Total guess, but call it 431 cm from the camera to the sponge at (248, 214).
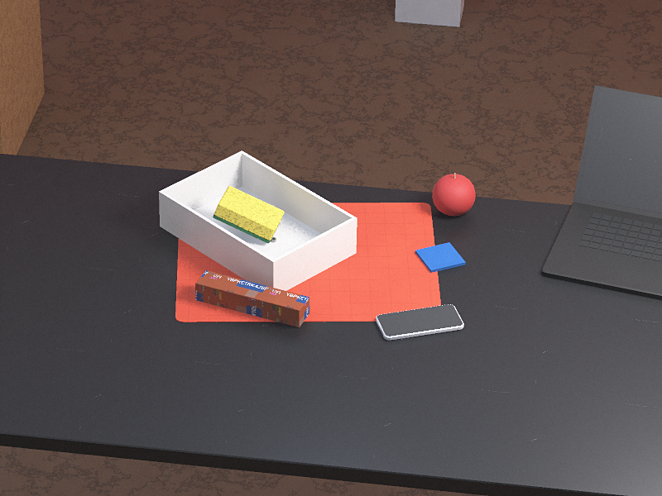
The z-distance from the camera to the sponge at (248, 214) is 460 cm.
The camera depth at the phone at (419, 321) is 443 cm.
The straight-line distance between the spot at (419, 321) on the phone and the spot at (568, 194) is 190 cm.
